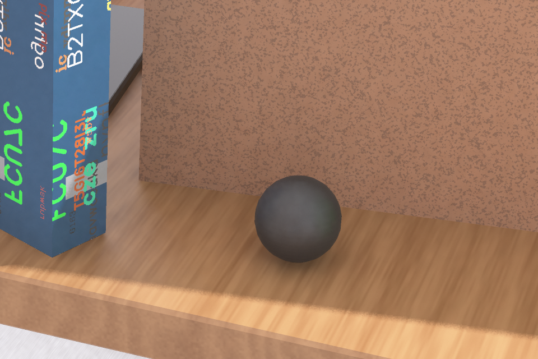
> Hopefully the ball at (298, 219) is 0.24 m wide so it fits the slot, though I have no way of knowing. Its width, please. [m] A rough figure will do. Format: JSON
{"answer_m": 0.04}
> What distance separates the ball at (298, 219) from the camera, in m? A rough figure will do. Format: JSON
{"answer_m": 0.88}
